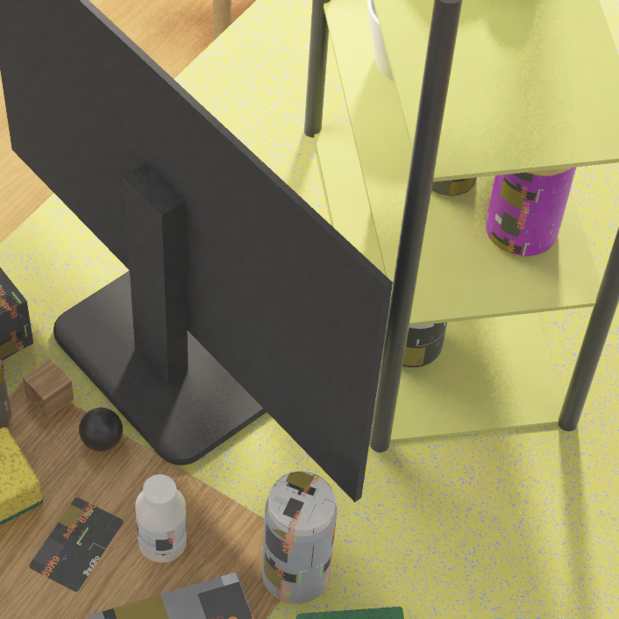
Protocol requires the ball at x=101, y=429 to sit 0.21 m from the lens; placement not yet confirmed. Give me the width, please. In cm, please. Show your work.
Distance from the camera ≈ 166.2 cm
Opposite edges: (79, 429), (122, 429)
Apparent size = 122 - 79 = 43 px
Focal length ≈ 1730 px
True size = distance from the camera · apparent size / focal length = 166.2 · 43 / 1730 = 4.1 cm
